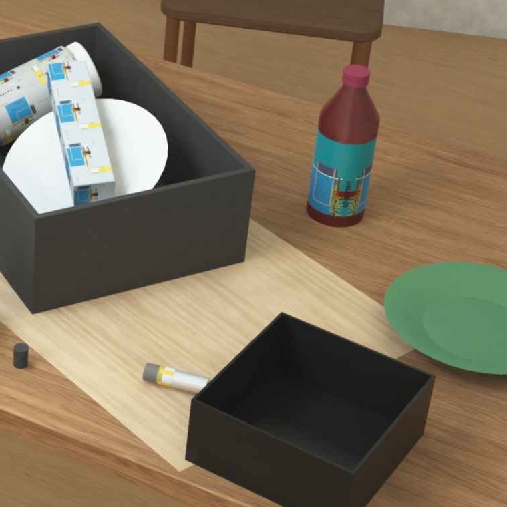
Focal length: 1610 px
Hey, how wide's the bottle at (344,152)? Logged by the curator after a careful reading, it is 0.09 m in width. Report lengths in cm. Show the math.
True span = 9.0 cm, as given
There's nothing to calculate: the width is 9.0 cm.
